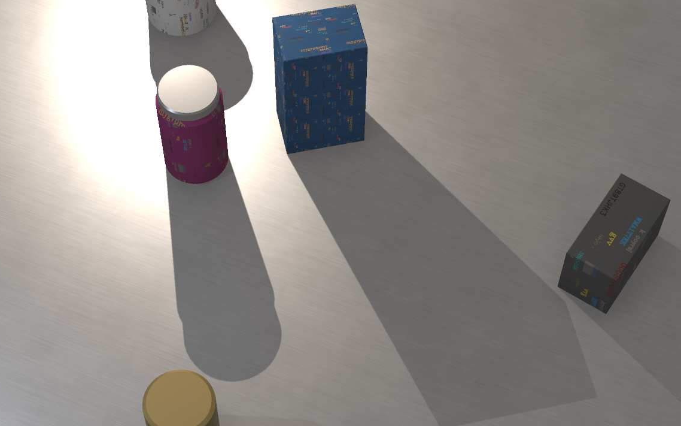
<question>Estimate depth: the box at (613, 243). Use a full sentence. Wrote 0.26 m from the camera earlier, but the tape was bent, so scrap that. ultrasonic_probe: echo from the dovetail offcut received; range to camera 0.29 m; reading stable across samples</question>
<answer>The box at (613, 243) has a depth from the camera of 1.69 m.</answer>
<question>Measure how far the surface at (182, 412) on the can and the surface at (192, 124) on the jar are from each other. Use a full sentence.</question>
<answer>From the surface at (182, 412) on the can to the surface at (192, 124) on the jar it is 0.34 m.</answer>
